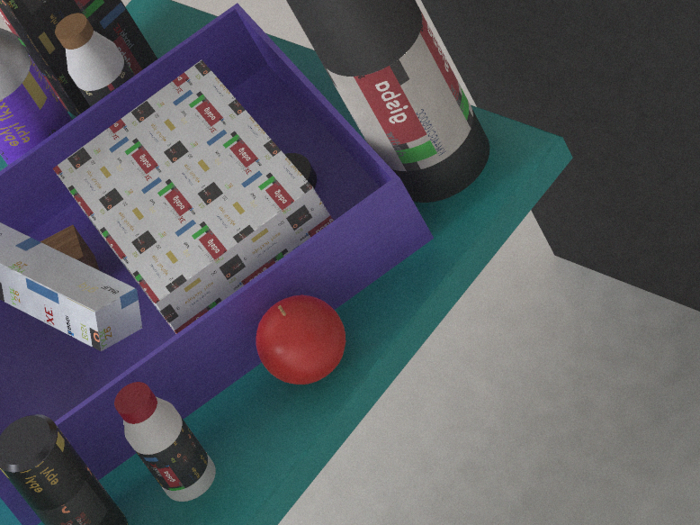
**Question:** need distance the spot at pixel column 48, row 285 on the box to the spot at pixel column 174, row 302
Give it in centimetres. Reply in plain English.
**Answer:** I'd say 12 cm.

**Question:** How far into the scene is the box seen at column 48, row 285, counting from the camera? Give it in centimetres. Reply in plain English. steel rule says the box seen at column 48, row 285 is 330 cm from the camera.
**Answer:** 330 cm.

